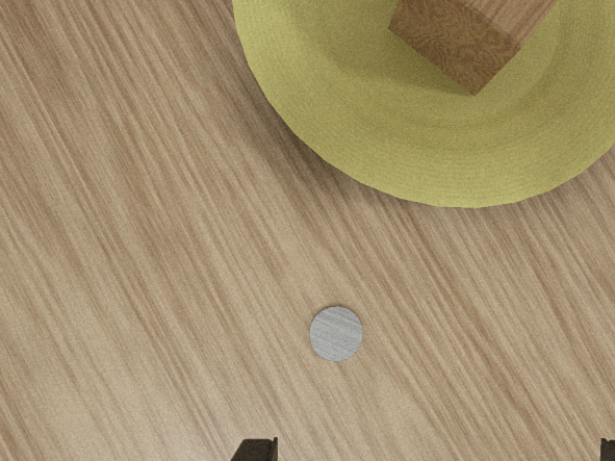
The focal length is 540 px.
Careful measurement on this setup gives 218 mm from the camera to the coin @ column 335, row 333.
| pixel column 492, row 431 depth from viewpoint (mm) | 218 |
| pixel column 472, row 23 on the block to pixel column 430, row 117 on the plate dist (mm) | 47 |
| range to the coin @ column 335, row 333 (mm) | 218 |
